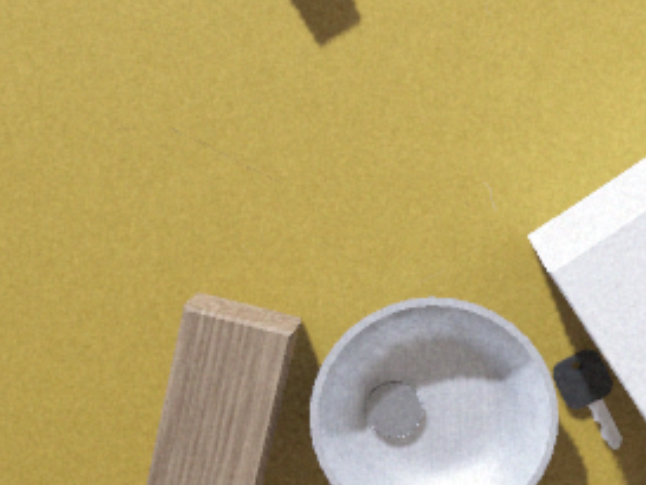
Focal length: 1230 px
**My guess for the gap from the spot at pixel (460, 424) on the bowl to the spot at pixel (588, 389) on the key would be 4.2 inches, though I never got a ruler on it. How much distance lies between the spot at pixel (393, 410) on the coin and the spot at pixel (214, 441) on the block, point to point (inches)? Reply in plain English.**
Taking depth into account, the spot at pixel (393, 410) on the coin and the spot at pixel (214, 441) on the block are 2.7 inches apart.

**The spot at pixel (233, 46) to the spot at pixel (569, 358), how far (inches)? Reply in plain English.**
Measured point to point, the spot at pixel (233, 46) and the spot at pixel (569, 358) are 6.8 inches apart.

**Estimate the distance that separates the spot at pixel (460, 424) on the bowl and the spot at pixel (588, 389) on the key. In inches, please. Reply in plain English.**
The Euclidean distance from the spot at pixel (460, 424) on the bowl to the spot at pixel (588, 389) on the key measures 2 inches.

